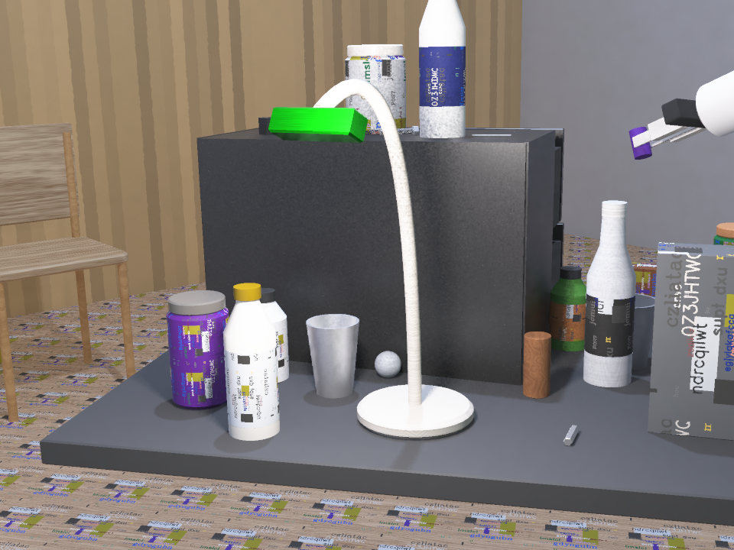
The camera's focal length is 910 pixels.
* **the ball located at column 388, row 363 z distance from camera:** 118 centimeters.
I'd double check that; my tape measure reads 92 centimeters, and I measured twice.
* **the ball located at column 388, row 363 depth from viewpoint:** 92 centimeters.
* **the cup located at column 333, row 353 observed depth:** 86 centimeters.
